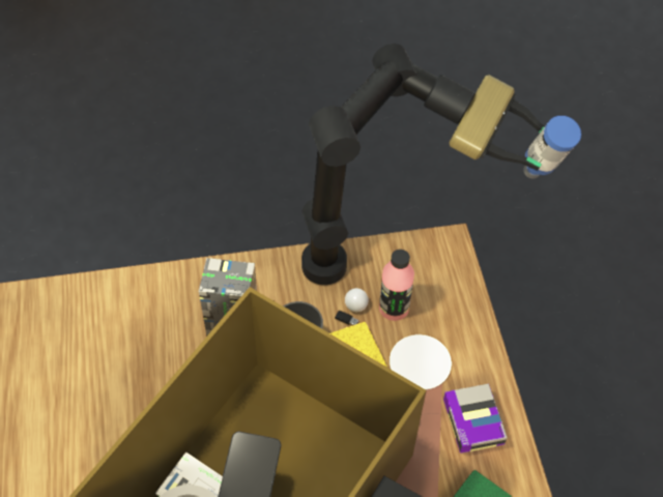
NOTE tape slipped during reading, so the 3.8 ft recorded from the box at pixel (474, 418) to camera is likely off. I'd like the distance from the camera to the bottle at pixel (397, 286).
Approximately 5.1 ft
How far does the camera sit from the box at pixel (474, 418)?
Approximately 4.9 ft
